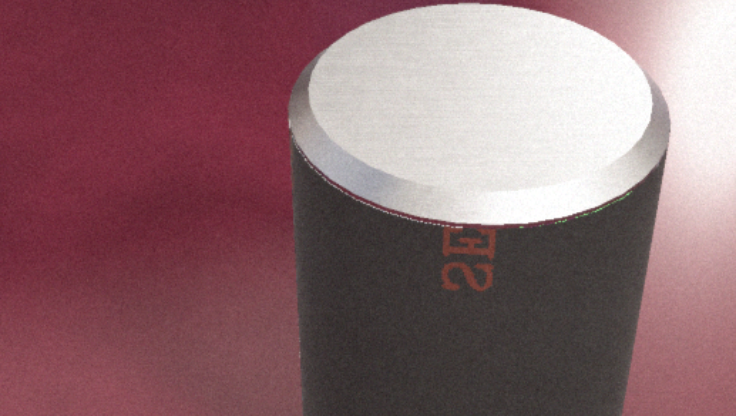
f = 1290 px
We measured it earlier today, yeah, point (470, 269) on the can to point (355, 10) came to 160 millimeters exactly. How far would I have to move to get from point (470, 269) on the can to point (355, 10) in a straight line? 160 millimeters
